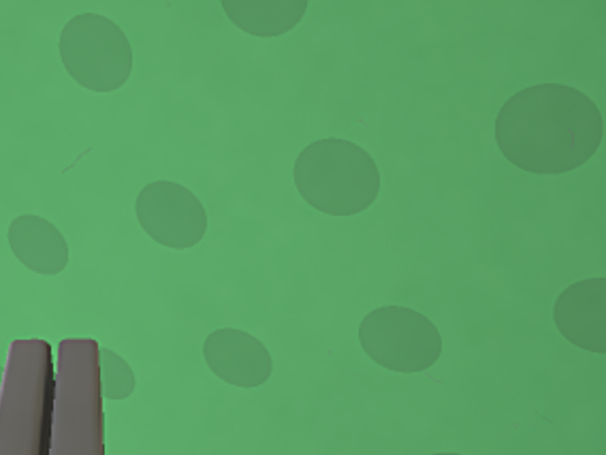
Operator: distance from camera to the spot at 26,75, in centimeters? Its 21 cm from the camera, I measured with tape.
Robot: 21 cm
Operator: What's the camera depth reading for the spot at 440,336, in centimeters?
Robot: Roughly 21.6 cm
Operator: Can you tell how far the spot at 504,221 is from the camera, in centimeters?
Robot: Roughly 19.7 cm
